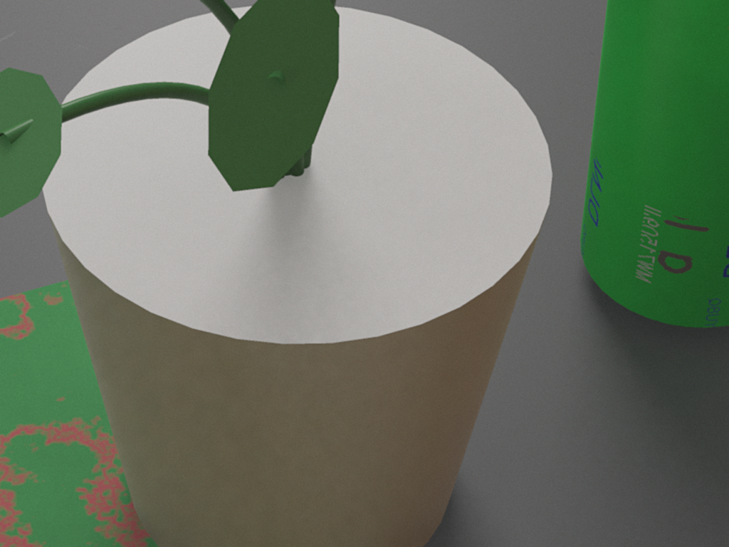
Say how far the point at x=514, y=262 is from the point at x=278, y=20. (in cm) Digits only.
14

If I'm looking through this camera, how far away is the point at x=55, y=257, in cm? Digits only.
86.5

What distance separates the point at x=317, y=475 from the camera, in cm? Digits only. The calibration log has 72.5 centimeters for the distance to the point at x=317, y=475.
72.5

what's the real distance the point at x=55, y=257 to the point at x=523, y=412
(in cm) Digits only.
15

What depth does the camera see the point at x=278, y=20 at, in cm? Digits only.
58.1

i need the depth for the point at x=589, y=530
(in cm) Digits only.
79.3

